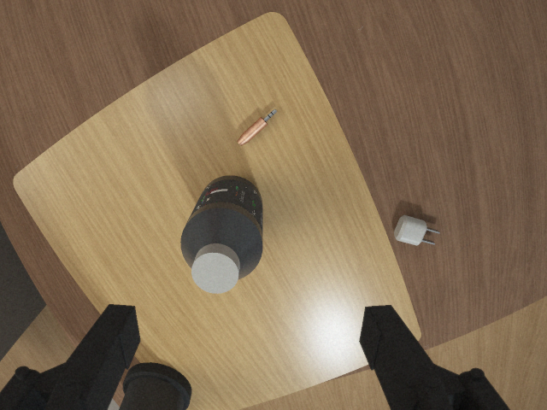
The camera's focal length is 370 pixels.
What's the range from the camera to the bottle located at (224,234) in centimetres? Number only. 24
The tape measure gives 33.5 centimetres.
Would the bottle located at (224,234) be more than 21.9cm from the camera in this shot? yes
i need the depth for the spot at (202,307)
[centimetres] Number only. 53.5
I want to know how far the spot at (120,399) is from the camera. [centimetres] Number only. 61.1
